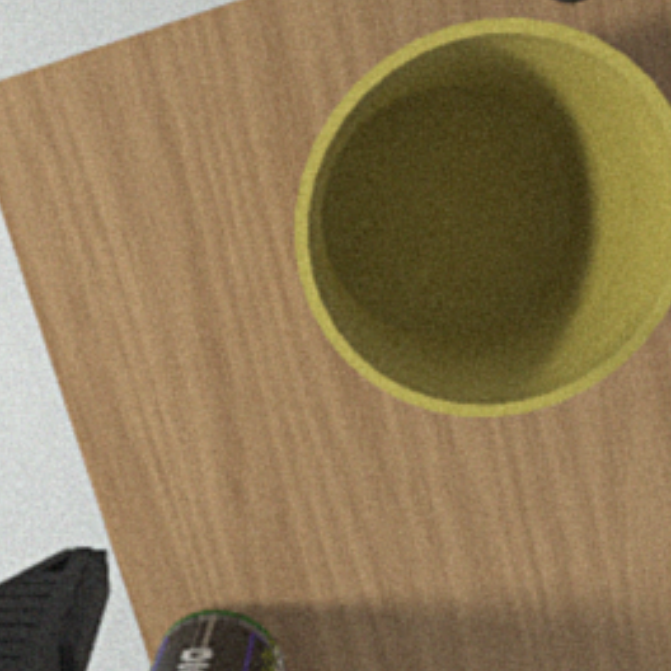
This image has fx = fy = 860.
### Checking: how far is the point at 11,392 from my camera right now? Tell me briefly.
Measured from the camera, the point at 11,392 is 324 millimeters away.

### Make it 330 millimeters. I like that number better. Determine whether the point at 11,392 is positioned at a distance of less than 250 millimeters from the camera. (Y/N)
N

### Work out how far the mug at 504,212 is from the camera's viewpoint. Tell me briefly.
In camera coordinates, the mug at 504,212 has a depth of 307 millimeters.

